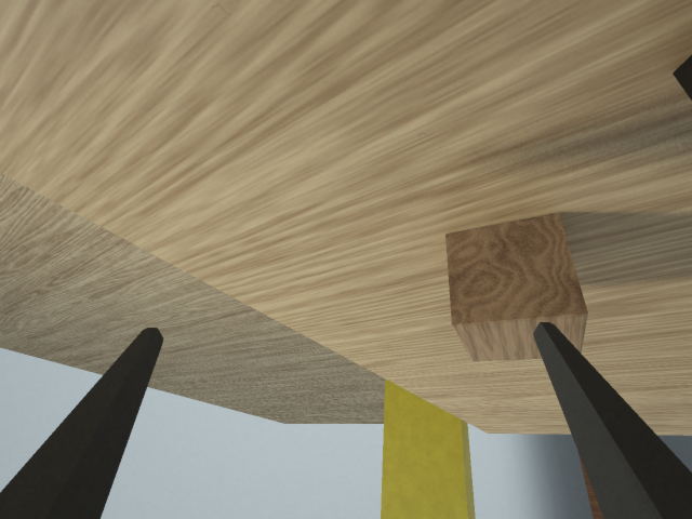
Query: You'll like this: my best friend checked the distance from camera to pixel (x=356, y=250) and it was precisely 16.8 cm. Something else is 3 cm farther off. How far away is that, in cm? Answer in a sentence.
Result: That would be 19.8 cm.
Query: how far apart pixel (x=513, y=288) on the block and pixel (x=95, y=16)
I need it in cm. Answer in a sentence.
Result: It comes to 14.6 cm.
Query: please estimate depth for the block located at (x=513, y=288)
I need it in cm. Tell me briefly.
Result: 12.6 cm.
